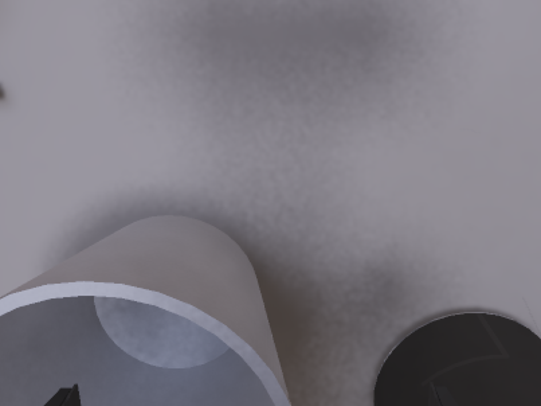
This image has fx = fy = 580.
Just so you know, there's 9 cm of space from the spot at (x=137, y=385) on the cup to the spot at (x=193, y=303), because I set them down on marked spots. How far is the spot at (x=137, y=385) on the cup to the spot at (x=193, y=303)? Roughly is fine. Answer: 9 cm
